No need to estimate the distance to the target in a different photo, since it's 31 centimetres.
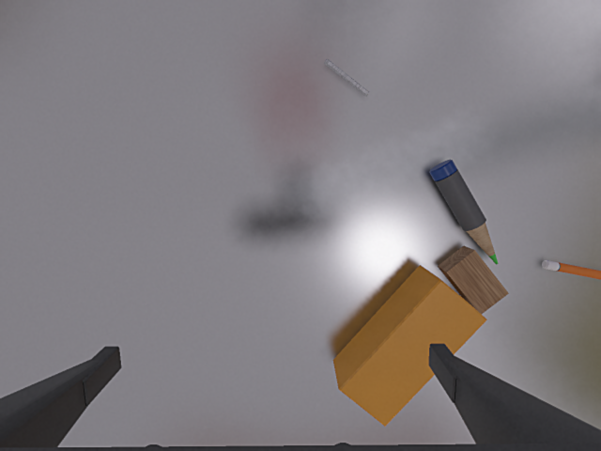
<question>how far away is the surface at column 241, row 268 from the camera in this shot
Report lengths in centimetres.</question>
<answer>Looks like 29 centimetres.</answer>
